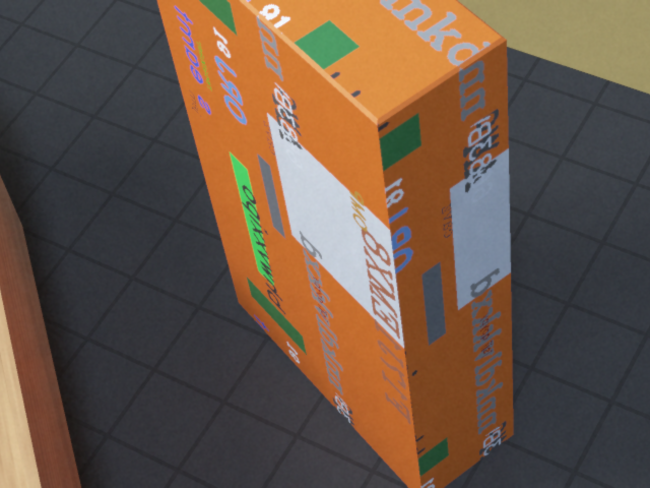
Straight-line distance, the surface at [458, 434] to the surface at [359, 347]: 4.4 cm.
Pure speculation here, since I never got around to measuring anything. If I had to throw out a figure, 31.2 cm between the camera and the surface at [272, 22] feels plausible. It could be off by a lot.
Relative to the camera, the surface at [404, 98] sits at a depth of 32.1 cm.
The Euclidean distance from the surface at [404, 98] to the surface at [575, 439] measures 17.7 cm.
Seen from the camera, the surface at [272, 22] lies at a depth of 33.8 cm.
